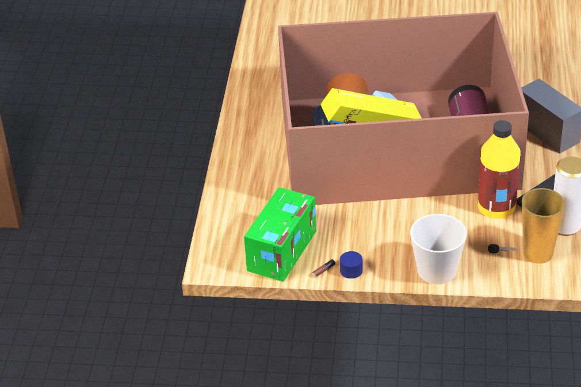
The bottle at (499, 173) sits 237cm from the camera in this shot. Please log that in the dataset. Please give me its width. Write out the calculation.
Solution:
Distance = 237.0 cm (from the question)
Edge pixels: (480, 168), (518, 170)
Size in pixels = sqrt((518 - 480)**2 + (170 - 168)**2) = 38 px
Focal length ~ 1430 px
Actual size = distance * size in pixels / focal length = 237.0 * 38 / 1430 = 6.3 cm
